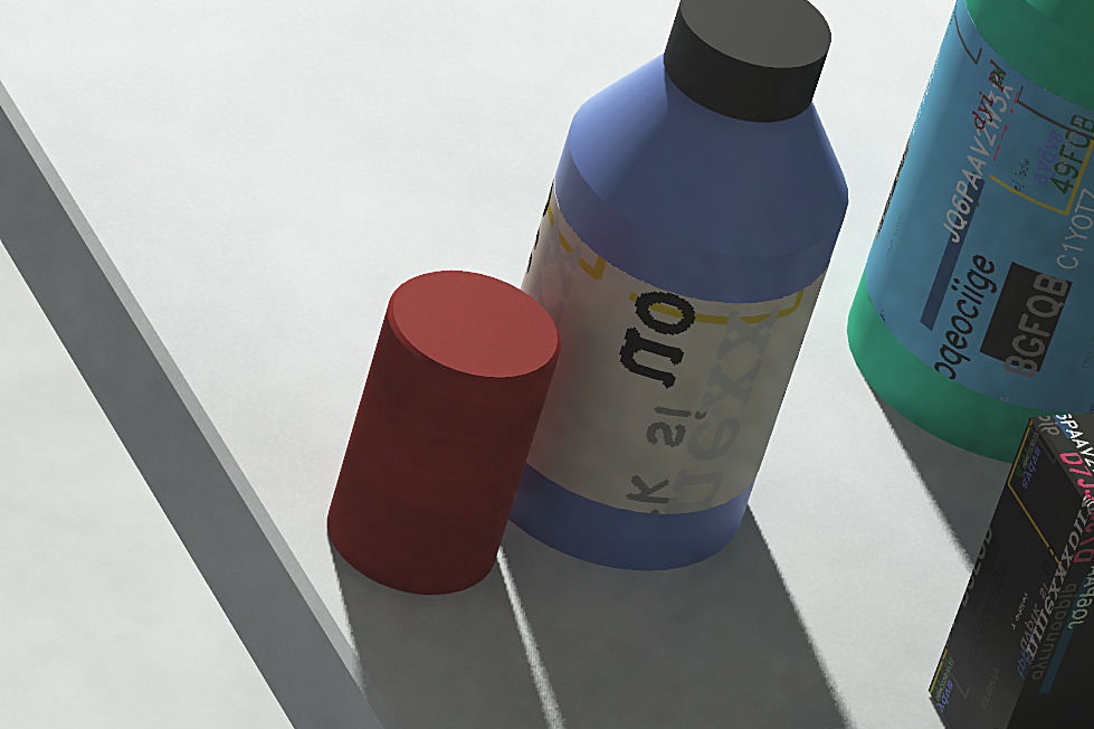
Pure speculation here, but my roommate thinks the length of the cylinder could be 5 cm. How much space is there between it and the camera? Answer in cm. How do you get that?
Actual size ≈ 6.3 cm
Endpoints: (398, 589), (488, 276)
Size in pixels = √((488 − 398)² + (589 − 276)²) = 326 px
Focal length ≈ 6040 px
Depth = focal length × actual size ÷ size in pixels = 6040 × 6.3 ÷ 326 = 116.7 cm
